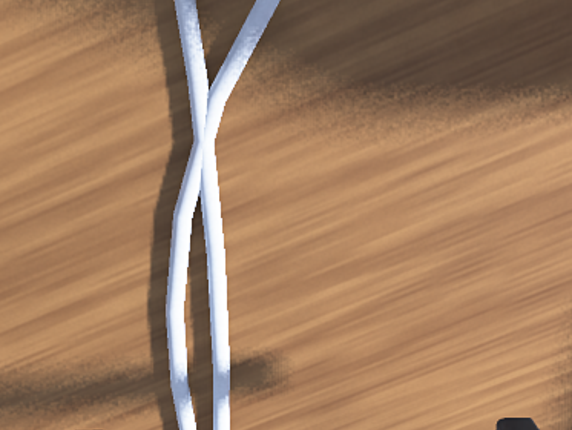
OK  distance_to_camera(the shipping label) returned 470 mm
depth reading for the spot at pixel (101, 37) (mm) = 129
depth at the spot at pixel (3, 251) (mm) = 140
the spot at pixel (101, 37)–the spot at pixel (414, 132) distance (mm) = 62
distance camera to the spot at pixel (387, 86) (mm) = 133
